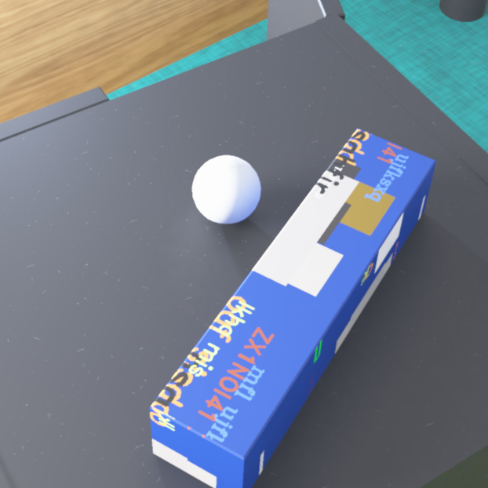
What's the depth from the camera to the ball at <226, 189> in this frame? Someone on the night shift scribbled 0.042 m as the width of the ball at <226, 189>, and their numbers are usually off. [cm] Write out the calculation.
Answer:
Physical size ≈ 3.4 cm
Edge pixels: (193, 189), (260, 189)
Size in the image = 260 − 193 = 67 px
Focal length ≈ 990 px
Depth = focal length × physical size / size in the image = 990 × 3.4 / 67 = 50.2 cm
